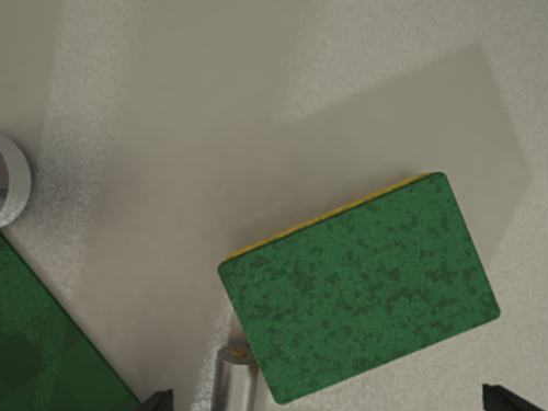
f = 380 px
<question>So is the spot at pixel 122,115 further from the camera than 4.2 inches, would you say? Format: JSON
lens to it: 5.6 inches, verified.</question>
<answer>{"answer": true}</answer>
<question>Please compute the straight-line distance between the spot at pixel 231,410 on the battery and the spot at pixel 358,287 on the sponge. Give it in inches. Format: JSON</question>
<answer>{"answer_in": 2.4}</answer>
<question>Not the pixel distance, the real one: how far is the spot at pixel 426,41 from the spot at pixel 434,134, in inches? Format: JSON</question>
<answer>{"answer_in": 1.3}</answer>
